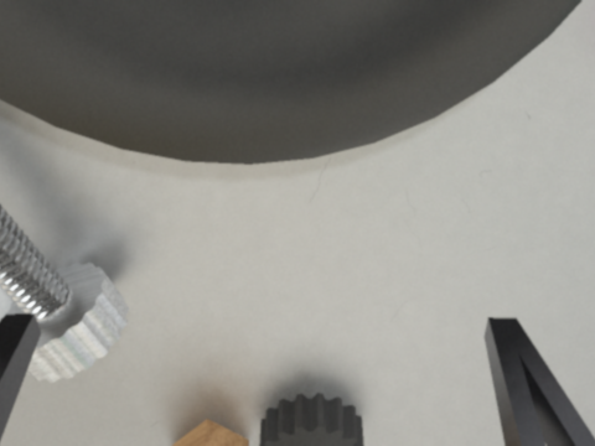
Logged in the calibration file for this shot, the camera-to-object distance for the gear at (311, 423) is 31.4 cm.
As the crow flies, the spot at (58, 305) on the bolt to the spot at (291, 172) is 9.3 cm.
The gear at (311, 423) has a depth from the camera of 31.4 cm.
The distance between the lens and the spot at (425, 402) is 32.6 cm.
